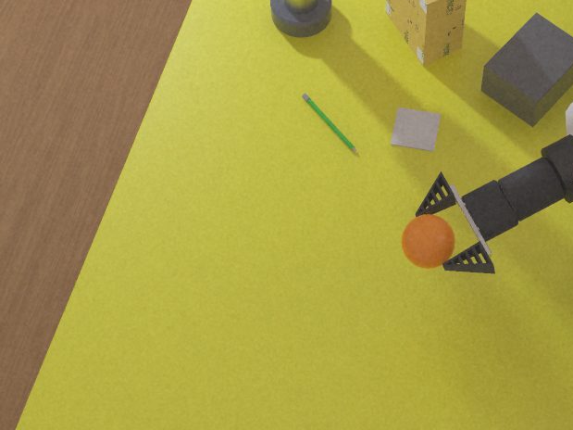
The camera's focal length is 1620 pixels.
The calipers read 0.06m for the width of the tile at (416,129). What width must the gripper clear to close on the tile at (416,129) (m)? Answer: 0.06m.
